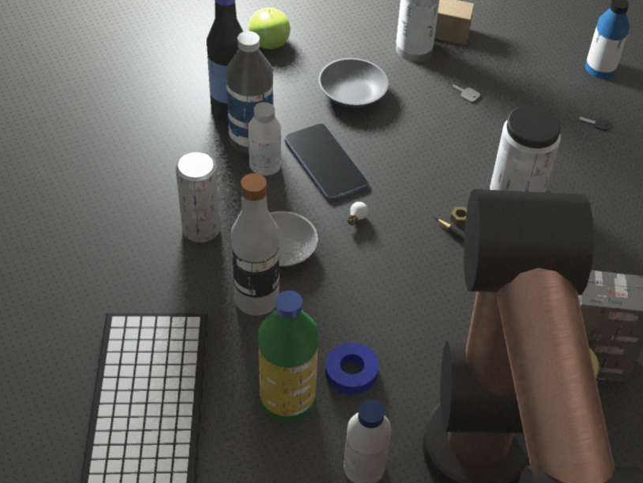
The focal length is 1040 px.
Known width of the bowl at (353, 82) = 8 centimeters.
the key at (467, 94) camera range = 126 centimeters
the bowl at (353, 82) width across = 8 centimeters
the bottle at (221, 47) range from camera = 110 centimeters
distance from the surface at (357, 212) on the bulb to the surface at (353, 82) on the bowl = 22 centimeters
